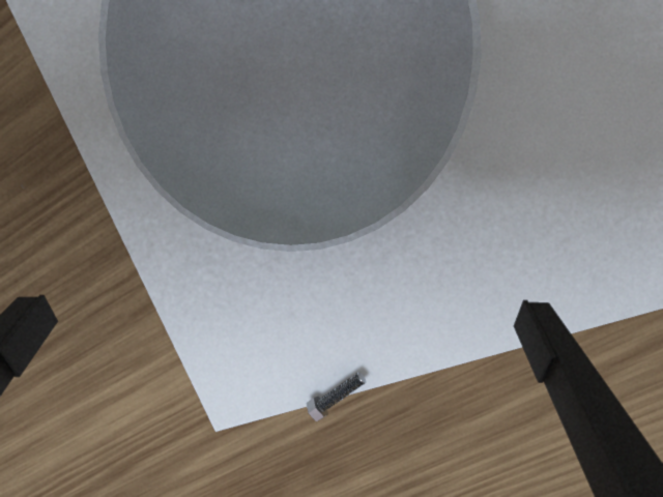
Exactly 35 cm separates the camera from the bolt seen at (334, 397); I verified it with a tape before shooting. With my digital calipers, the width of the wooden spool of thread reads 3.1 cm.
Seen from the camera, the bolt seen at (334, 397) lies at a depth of 35 cm.
